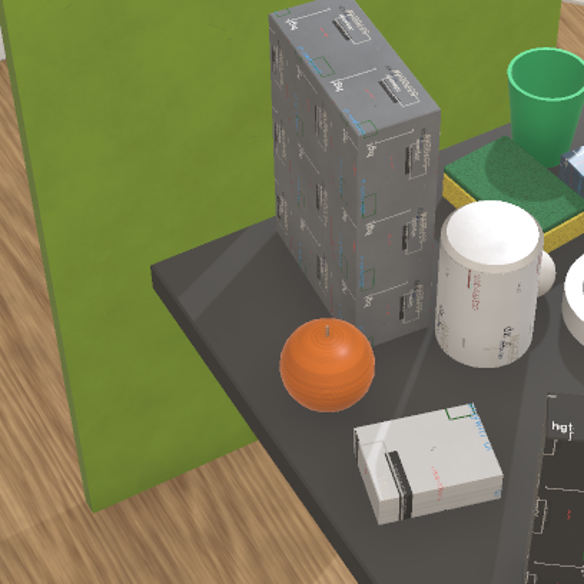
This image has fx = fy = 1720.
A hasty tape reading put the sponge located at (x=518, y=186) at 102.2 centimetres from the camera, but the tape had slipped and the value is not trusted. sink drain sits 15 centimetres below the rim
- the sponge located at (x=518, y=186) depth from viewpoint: 137.3 centimetres
